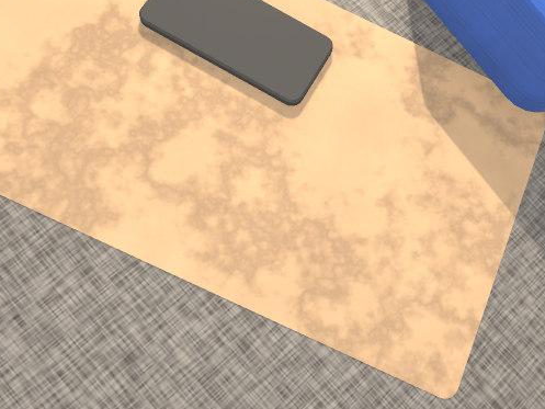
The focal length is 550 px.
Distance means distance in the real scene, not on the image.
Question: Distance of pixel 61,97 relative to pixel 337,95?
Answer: Roughly 22.1 centimetres

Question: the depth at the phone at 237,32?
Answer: Roughly 47.8 centimetres

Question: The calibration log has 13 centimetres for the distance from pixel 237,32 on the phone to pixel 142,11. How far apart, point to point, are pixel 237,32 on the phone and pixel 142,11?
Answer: 13 centimetres

